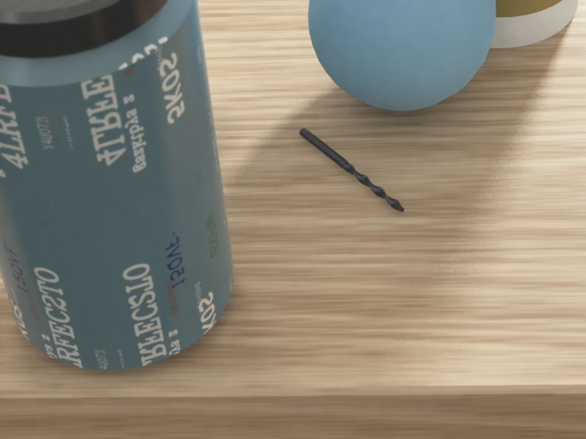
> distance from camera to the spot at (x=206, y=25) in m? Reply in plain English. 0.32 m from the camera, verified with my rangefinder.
0.32 m.
